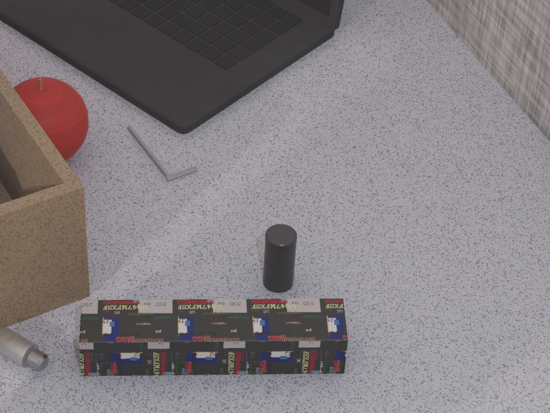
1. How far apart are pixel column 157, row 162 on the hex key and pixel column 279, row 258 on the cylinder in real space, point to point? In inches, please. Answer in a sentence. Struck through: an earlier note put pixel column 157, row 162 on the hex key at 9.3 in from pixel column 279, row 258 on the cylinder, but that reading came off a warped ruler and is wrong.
Measured in 3D, the distance from pixel column 157, row 162 on the hex key to pixel column 279, row 258 on the cylinder is 7.5 in.
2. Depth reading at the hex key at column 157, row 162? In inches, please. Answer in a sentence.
The hex key at column 157, row 162 has a depth from the camera of 53.6 in.
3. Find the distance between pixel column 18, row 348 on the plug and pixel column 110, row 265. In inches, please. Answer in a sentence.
Pixel column 18, row 348 on the plug and pixel column 110, row 265 are 5 in apart.
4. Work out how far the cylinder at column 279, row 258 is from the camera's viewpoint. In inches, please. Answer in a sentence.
The camera sees the cylinder at column 279, row 258 at a depth of 48.3 in.
